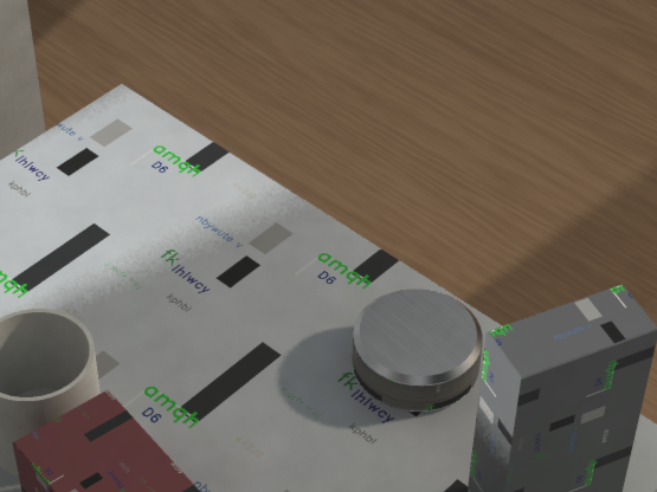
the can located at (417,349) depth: 108.1 cm
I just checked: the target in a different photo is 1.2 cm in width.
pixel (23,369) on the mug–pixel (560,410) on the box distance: 35.7 cm
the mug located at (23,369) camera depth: 107.5 cm
